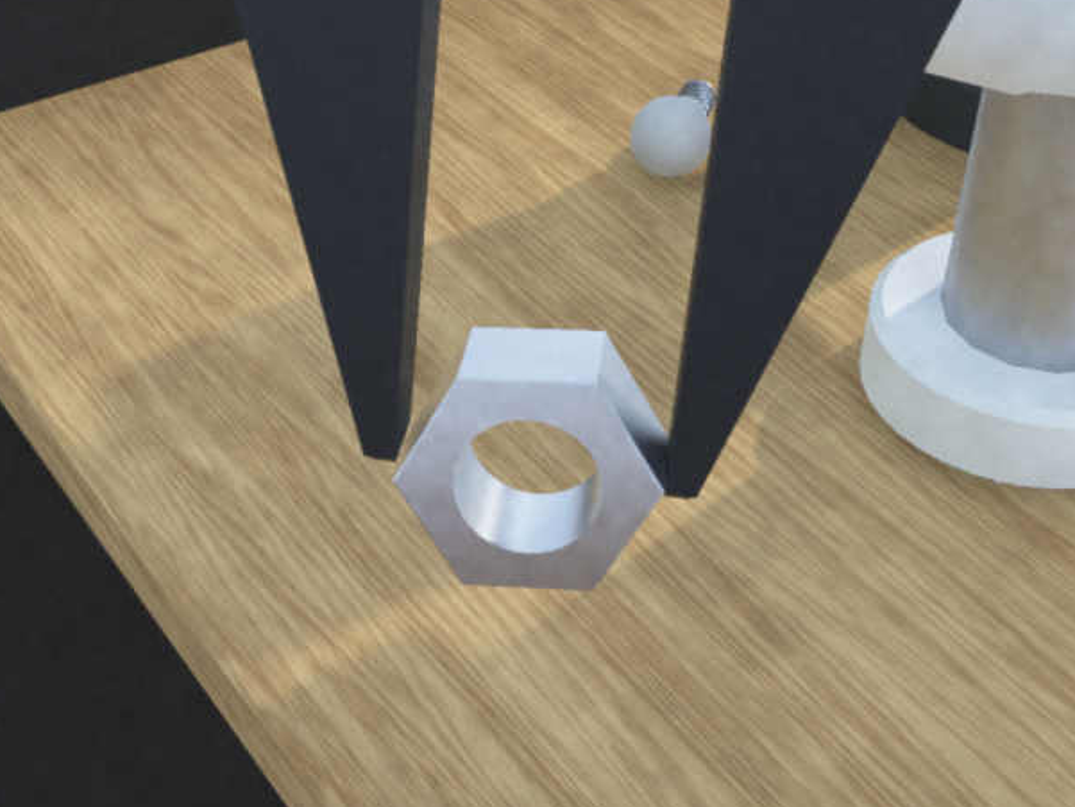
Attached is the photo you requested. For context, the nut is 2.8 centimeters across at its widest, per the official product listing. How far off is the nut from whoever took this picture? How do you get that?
True size ≈ 2.8 cm (from the question)
Edges: (402, 451), (665, 464)
Size in the image = √((665 − 402)² + (464 − 451)²) = 263 px
Focal length ≈ 1850 px
Depth = focal length × true size ÷ size in the image = 1850 × 2.8 ÷ 263 = 19.7 cm
